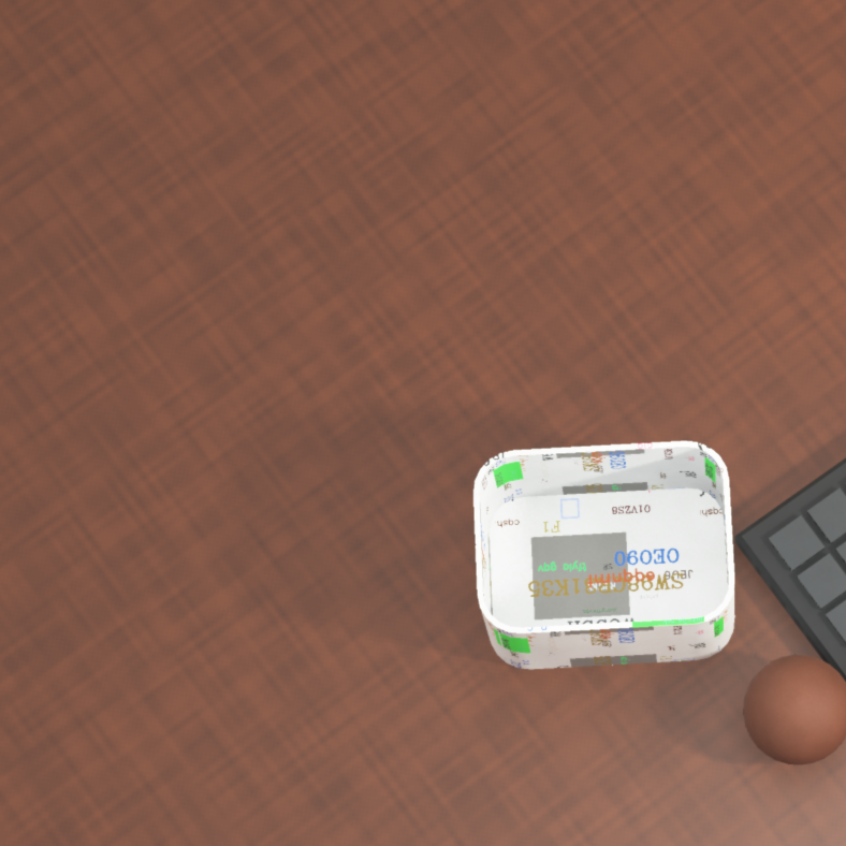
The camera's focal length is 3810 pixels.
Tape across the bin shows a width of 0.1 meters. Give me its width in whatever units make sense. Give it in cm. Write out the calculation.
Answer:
Actual size = 10.0 cm, as given
So the width is 10.0 cm.
